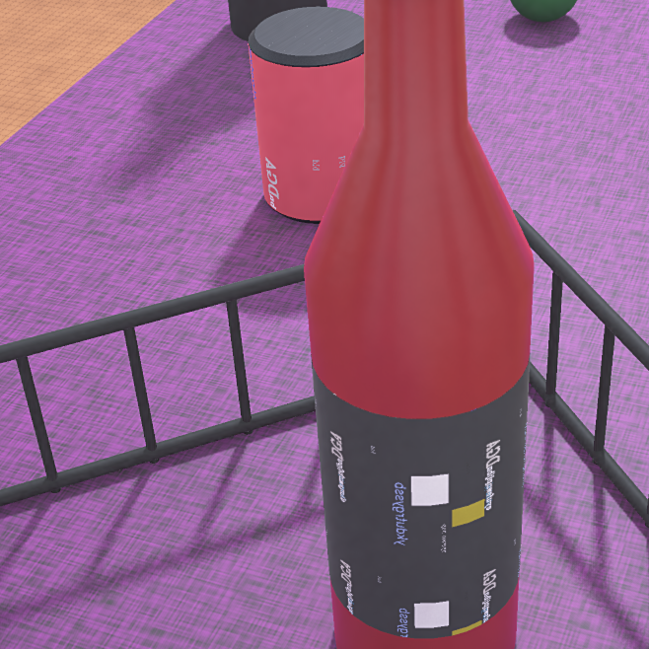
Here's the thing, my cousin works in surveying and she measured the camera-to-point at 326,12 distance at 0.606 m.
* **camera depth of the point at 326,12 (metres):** 0.606
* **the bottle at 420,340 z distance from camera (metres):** 0.316
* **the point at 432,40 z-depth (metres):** 0.289
